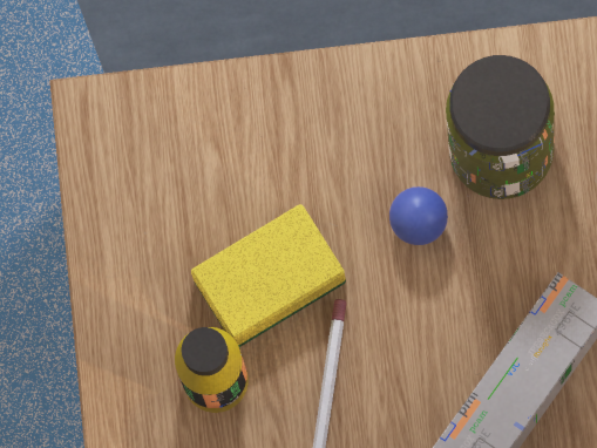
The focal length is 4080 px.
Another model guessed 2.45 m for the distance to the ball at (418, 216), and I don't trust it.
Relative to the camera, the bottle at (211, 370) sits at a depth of 2.66 m.
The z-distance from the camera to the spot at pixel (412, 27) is 3.44 m.
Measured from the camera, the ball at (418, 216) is 2.74 m away.
